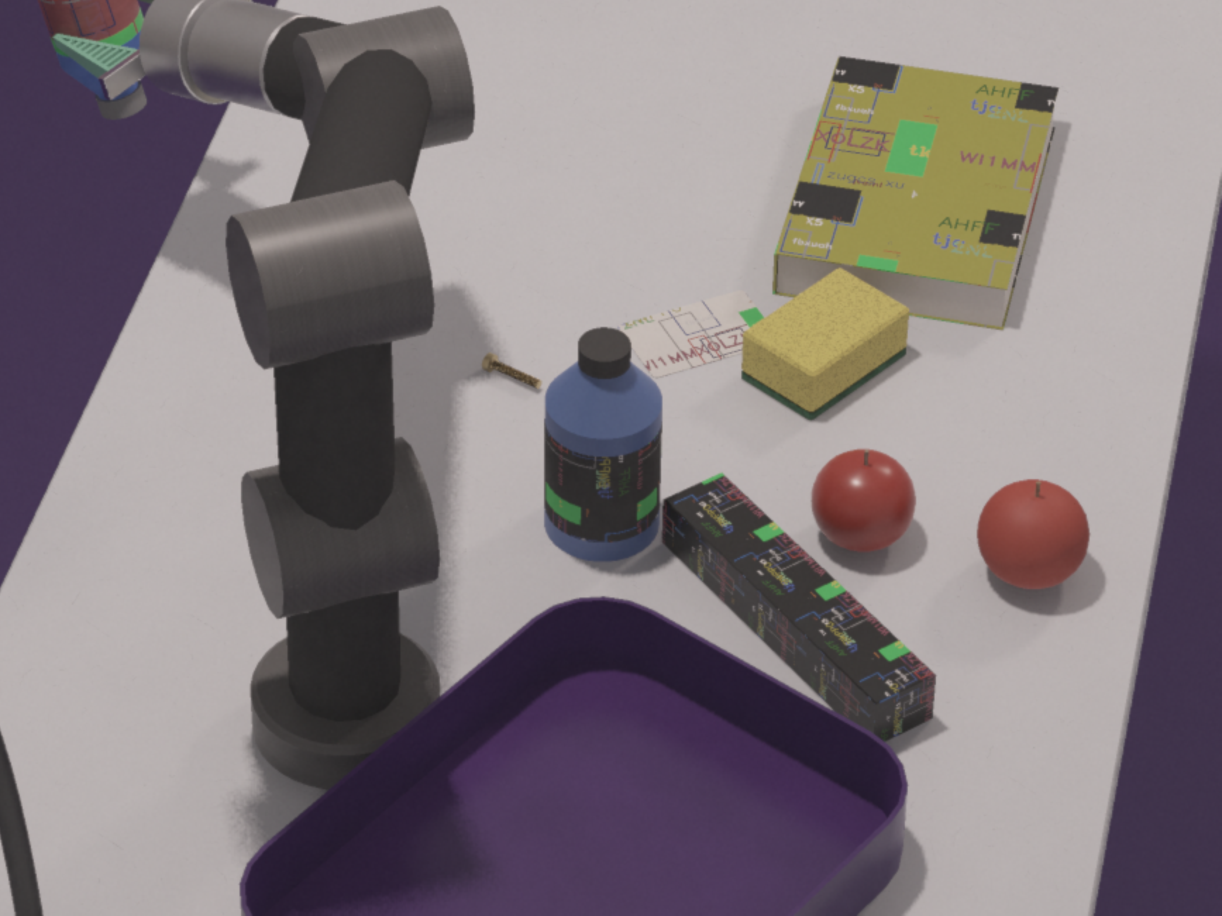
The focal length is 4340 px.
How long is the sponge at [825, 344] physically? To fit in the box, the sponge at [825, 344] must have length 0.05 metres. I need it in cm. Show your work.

Depth: about 260.0 cm
Edges: (758, 389), (890, 297)
Span in the image = sqrt((890 - 758)^2 + (389 - 297)^2) = 161 px
Physical span = depth * span in the image / focal length = 260.0 * 161 / 4340 = 9.6 cm
